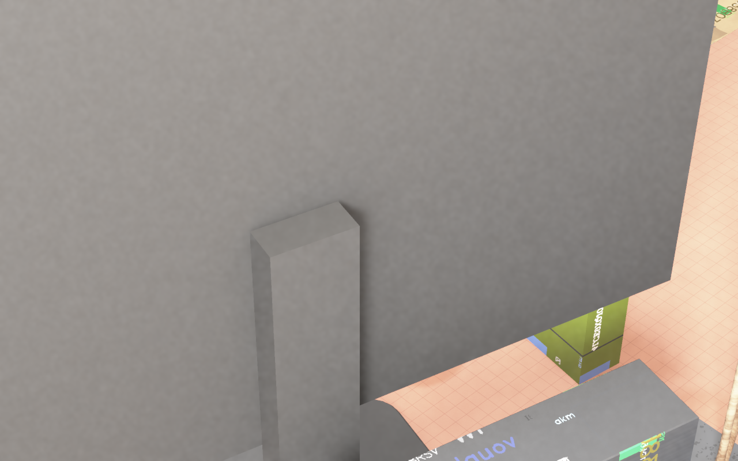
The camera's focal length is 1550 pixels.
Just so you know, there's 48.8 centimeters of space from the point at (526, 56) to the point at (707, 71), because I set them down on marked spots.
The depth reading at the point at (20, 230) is 59.2 centimeters.
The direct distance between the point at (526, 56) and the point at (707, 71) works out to 48.8 centimeters.
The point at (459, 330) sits 76.2 centimeters from the camera.
